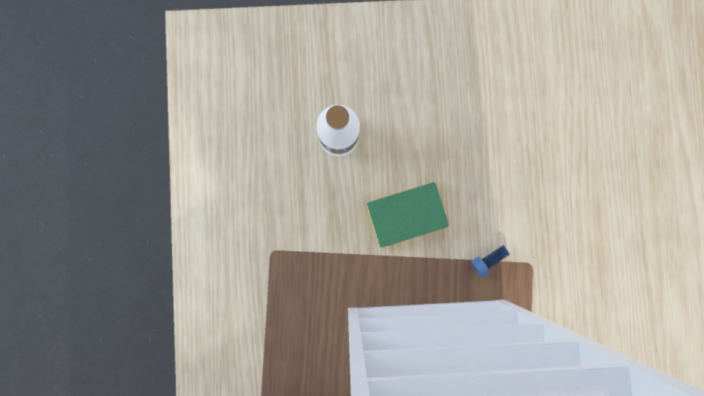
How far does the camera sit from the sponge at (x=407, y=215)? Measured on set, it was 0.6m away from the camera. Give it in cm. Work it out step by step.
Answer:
Depth = 60.0 cm (as stated)
No estimate is needed, so the answer is 60.0 cm.
